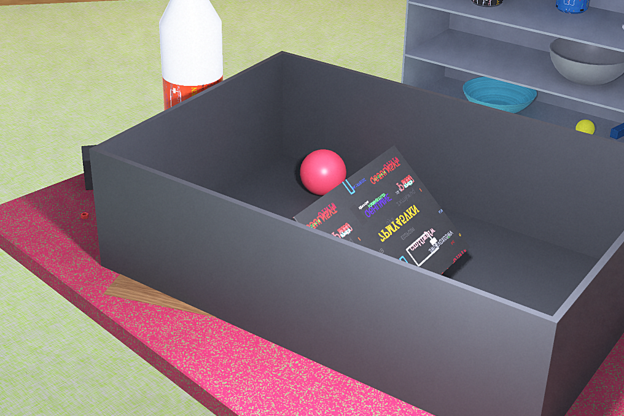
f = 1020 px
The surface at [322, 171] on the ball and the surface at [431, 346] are 453 mm apart.
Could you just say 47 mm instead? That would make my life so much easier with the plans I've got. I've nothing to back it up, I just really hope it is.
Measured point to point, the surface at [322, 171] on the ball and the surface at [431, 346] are 453 mm apart.
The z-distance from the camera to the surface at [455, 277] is 1306 mm.
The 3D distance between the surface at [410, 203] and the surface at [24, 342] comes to 1190 mm.
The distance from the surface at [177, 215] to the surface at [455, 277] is 368 mm.
